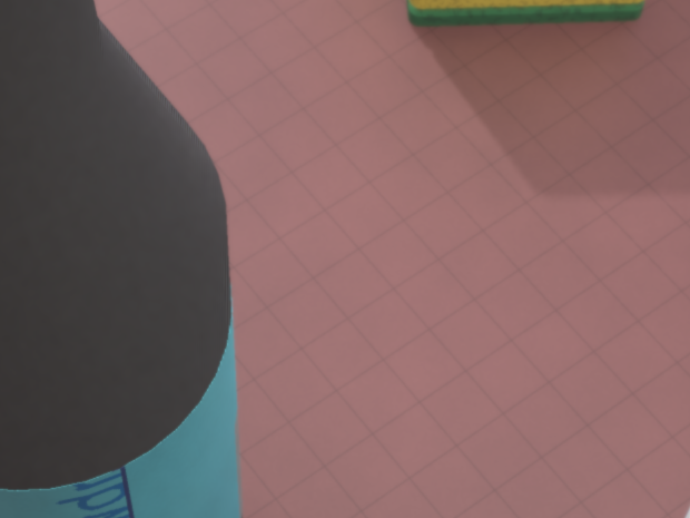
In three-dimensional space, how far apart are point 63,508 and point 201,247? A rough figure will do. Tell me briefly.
Measured in 3D, the distance from point 63,508 to point 201,247 is 0.05 m.
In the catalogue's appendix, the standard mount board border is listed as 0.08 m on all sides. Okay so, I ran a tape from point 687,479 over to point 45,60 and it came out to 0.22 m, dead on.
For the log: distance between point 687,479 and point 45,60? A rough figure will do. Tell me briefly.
A straight line from point 687,479 to point 45,60 would be 0.22 m long.
